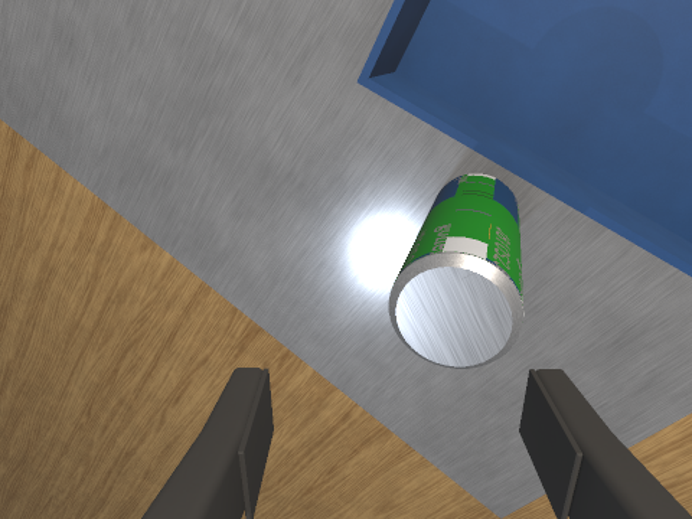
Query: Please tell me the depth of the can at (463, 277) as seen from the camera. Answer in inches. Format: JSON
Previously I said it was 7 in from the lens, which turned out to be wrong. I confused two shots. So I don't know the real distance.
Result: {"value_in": 6.9}
